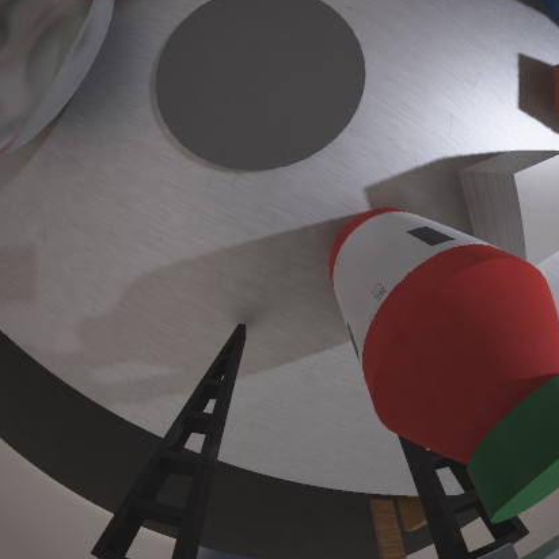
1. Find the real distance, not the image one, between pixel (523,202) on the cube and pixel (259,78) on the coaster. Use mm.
Looks like 125 mm.
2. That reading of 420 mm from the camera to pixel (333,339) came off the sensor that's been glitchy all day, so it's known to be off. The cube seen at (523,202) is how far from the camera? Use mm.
80 mm from the camera.
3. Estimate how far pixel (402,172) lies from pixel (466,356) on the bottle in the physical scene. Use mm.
Around 104 mm.
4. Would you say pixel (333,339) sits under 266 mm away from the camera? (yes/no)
Yes
